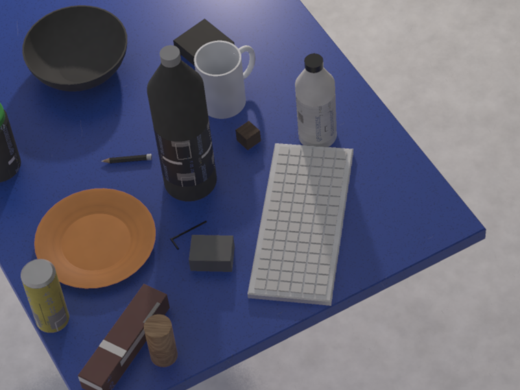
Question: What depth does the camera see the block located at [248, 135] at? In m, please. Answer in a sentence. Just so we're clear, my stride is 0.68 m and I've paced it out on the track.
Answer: The camera depth at the block located at [248, 135] is 2.57 m.

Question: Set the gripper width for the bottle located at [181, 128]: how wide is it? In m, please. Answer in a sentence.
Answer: The width across the bottle located at [181, 128] works out to 0.09 m.

